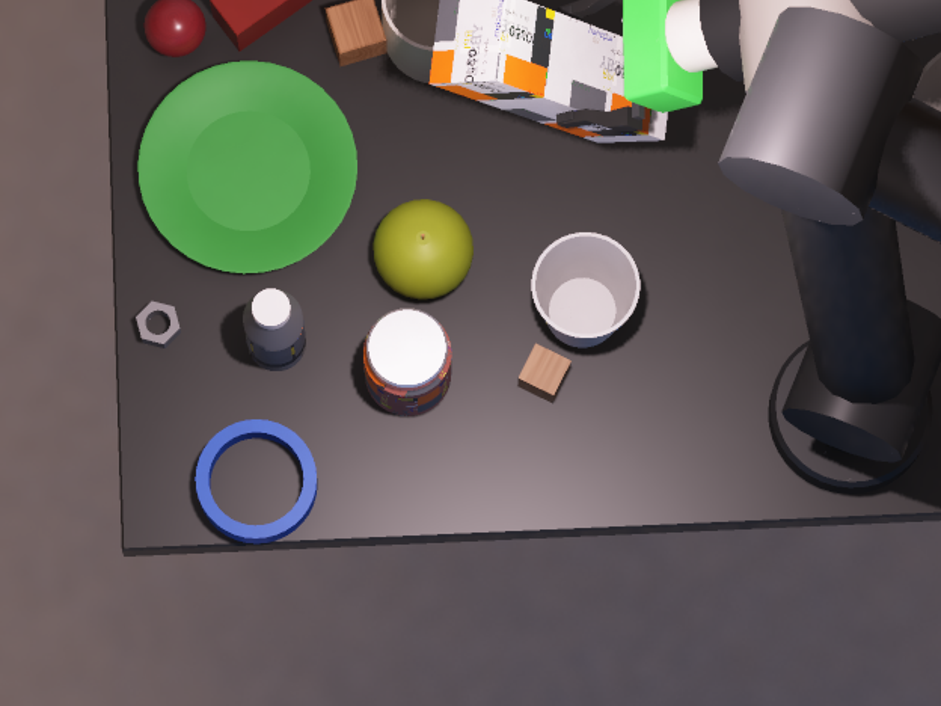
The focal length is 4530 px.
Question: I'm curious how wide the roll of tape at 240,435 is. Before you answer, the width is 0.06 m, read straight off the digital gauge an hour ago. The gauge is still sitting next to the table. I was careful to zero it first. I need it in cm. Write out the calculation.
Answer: Real span ≈ 6.0 cm (as stated)
So the width is 6.0 cm.
